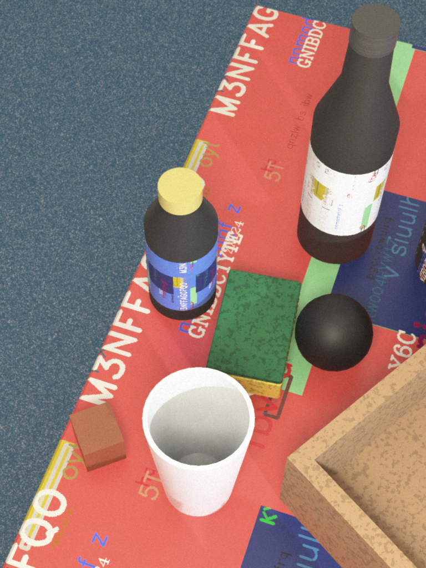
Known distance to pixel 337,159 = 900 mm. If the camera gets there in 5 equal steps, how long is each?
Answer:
180 mm.
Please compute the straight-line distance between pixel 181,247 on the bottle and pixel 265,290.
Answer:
115 mm.
